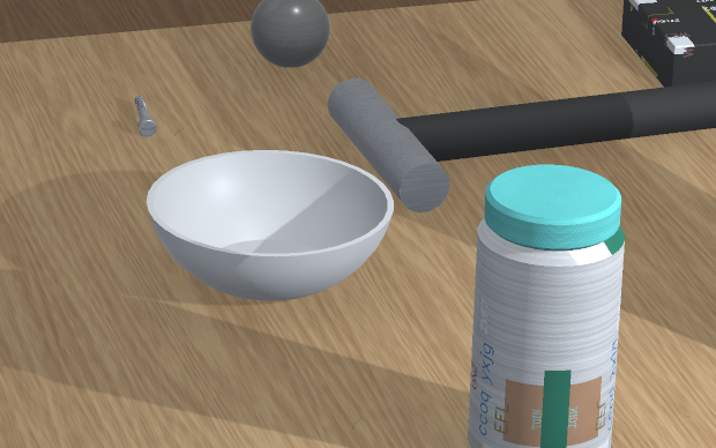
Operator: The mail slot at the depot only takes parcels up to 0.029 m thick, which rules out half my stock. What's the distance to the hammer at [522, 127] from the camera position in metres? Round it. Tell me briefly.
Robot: Around 1.8 m.
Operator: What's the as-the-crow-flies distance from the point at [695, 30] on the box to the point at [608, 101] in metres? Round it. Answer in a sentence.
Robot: My estimate is 0.1 m.
